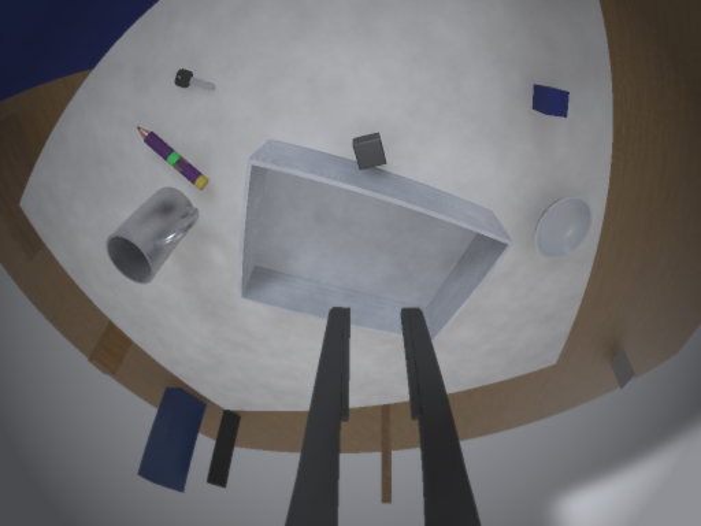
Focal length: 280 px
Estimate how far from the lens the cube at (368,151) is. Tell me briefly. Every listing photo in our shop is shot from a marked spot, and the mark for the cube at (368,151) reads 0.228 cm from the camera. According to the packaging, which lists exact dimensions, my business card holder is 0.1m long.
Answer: 0.228 cm can't be right. It looks like about 0.228m.
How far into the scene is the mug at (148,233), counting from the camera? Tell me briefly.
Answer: Estimated at 0.224m.
